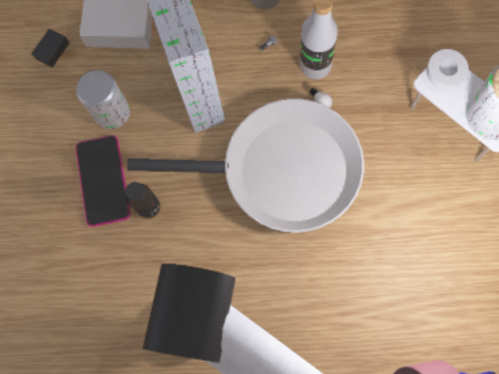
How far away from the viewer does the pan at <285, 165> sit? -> 120 cm.
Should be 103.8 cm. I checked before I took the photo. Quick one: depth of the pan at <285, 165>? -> 103.8 cm.
